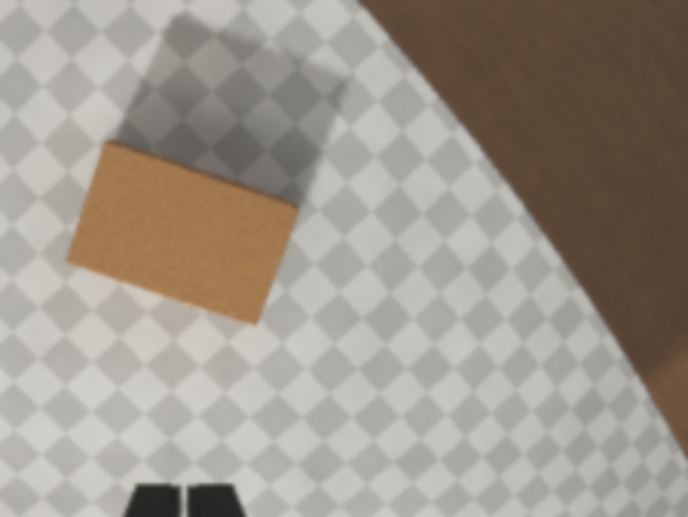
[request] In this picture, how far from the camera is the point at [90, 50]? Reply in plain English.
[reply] The depth of the point at [90, 50] is 0.354 meters.
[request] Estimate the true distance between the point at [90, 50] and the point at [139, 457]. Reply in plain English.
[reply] Straight-line distance, the point at [90, 50] to the point at [139, 457]: 0.243 meters.
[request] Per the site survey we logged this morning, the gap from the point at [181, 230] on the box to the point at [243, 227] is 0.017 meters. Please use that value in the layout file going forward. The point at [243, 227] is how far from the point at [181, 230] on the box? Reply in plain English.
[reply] From the point at [181, 230] on the box to the point at [243, 227] it is 0.017 meters.
